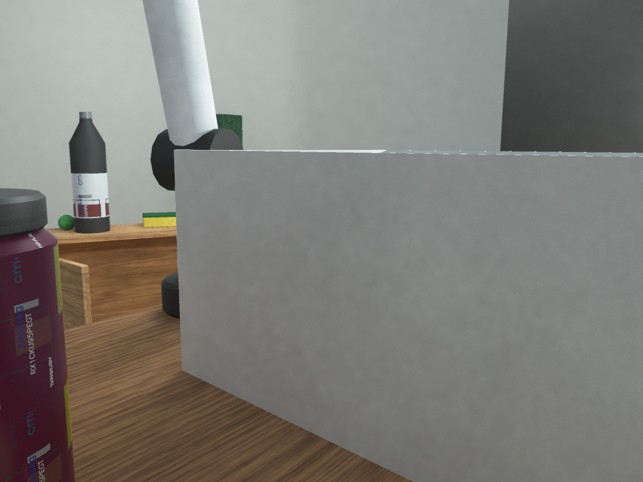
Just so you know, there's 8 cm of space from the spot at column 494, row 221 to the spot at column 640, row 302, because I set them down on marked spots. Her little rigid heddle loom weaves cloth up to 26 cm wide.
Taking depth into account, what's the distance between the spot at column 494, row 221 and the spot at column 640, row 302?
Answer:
8 cm
